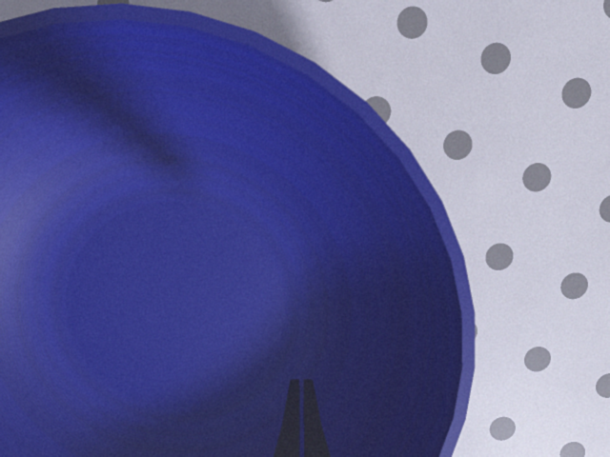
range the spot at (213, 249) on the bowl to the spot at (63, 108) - 55 mm
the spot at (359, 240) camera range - 133 mm
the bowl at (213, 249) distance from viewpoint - 146 mm
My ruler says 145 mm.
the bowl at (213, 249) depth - 145 mm
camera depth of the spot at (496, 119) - 144 mm
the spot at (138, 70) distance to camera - 114 mm
